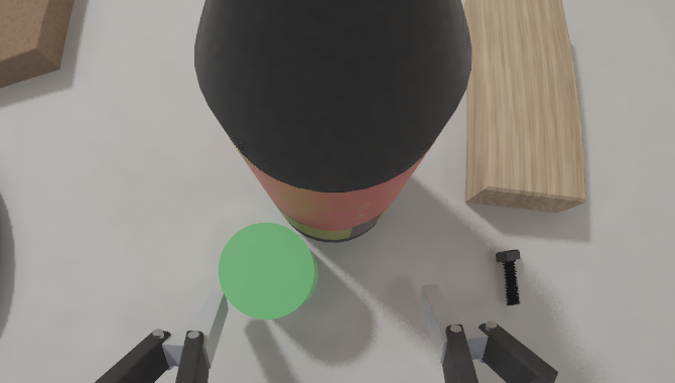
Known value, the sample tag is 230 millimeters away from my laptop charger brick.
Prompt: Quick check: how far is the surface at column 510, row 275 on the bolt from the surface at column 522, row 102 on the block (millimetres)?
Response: 89

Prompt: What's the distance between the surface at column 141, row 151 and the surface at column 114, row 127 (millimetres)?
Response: 27

